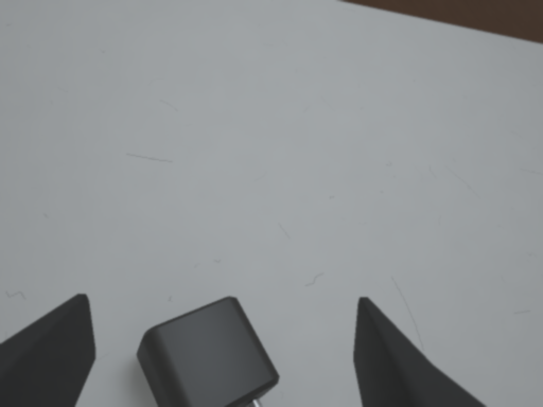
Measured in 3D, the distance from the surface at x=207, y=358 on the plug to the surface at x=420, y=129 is 9.6 inches.
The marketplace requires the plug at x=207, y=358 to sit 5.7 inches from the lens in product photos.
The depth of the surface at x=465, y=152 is 13.2 inches.
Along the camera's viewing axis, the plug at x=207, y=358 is 6.1 inches out.
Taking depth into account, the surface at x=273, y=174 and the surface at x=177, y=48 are 4.3 inches apart.
